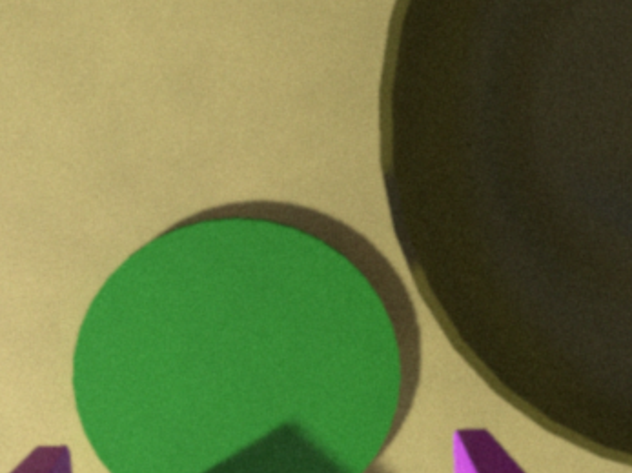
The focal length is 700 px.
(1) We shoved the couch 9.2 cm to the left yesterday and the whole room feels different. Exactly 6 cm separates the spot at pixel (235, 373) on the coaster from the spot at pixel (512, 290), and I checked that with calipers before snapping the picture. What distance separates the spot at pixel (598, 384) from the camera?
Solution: 14 cm
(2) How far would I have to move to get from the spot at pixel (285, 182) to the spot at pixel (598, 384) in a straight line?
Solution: 7 cm
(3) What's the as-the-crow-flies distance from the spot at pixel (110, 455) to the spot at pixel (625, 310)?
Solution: 11 cm
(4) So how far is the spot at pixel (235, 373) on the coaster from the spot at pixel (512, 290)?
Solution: 6 cm
